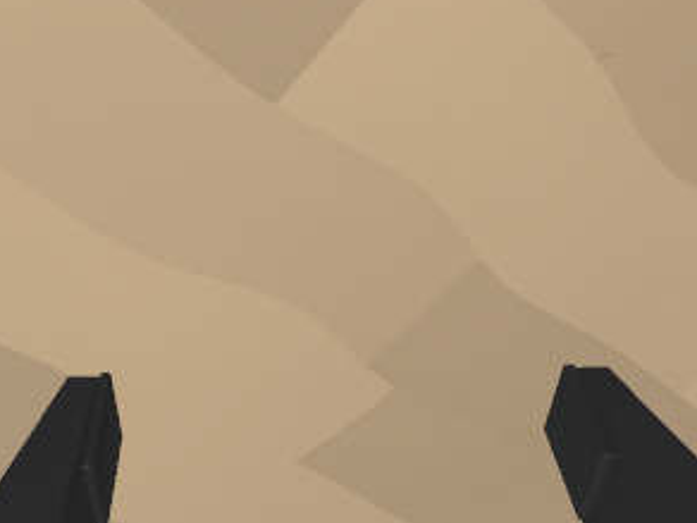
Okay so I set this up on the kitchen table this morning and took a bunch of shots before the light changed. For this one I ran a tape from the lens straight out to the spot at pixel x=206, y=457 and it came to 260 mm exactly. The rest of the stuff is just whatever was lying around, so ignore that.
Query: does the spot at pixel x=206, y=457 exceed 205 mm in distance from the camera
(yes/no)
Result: yes
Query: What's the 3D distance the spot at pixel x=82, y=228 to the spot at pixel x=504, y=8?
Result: approx. 118 mm
